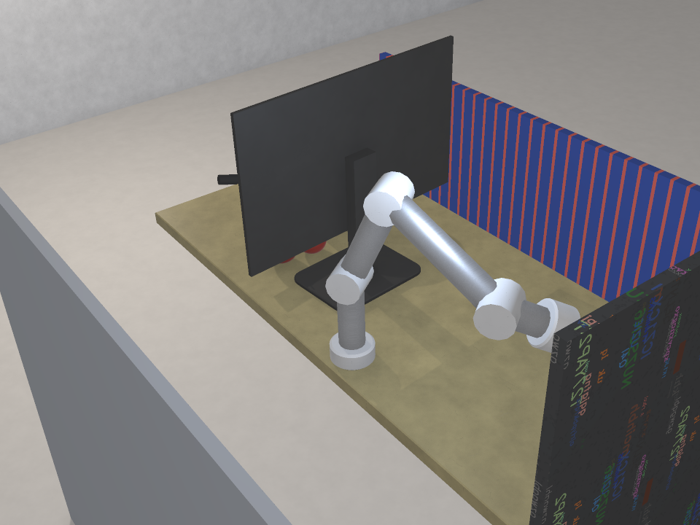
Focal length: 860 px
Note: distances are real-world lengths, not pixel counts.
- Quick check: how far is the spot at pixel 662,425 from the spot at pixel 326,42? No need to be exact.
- 4.2 m.
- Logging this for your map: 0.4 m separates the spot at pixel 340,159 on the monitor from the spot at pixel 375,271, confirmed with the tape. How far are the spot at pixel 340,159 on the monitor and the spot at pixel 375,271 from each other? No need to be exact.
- 0.4 m.
